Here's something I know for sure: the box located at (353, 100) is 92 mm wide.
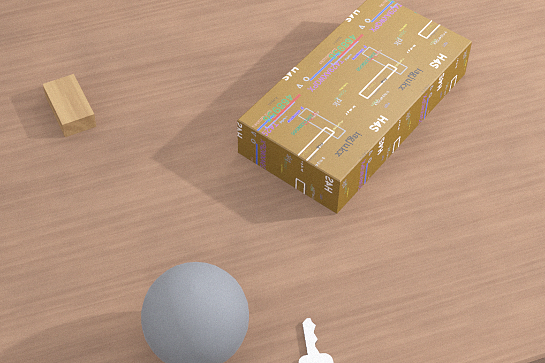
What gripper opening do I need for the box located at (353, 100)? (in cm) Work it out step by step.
Physical span: about 9.2 cm (your figure)
So the width is 9.2 cm.
